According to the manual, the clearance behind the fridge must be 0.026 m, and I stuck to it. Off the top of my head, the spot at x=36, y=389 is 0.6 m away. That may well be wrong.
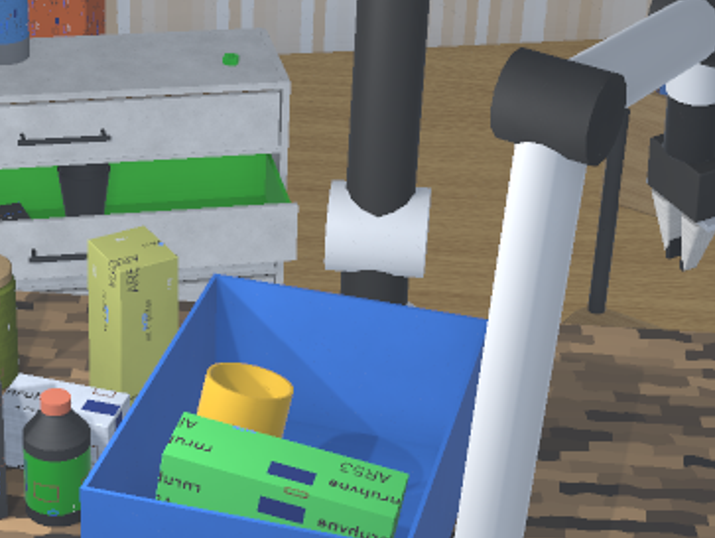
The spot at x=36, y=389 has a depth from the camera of 2.1 m.
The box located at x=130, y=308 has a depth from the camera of 2.1 m.
